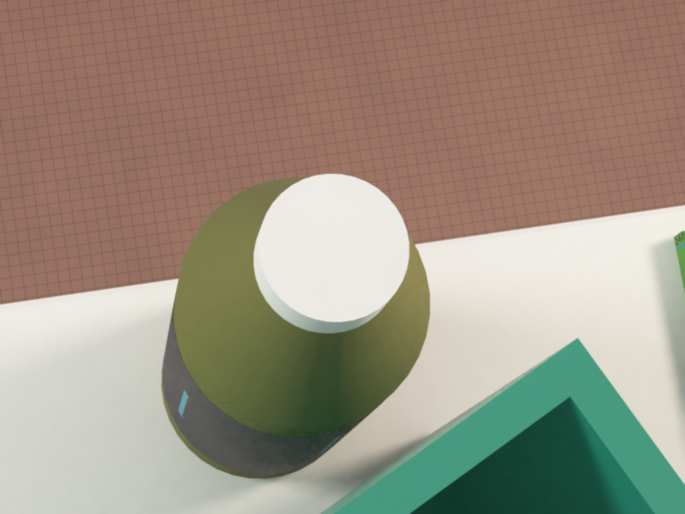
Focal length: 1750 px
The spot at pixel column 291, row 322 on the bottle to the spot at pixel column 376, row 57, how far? 97 cm
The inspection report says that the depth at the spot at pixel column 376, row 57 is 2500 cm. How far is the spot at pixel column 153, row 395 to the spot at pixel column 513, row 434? 18.6 cm
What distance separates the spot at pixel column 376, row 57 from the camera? Roughly 130.9 cm. The 2500 cm figure must have the wrong number or unit.
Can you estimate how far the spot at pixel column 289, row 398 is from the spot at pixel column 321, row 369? 1.4 cm
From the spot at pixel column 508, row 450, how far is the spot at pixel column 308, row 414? 6.1 cm
